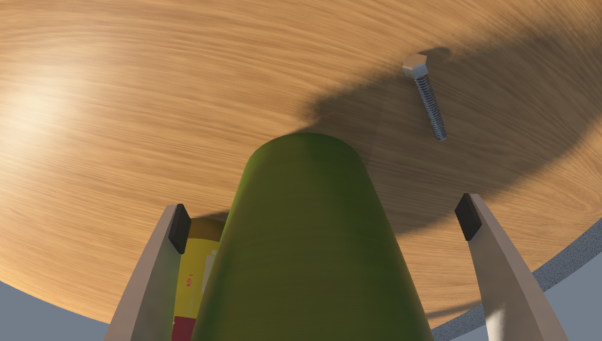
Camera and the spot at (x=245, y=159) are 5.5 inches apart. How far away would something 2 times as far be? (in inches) 11 inches
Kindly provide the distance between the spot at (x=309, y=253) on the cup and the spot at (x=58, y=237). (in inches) 10.4 inches
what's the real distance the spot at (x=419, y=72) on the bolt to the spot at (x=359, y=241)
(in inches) 2.5 inches
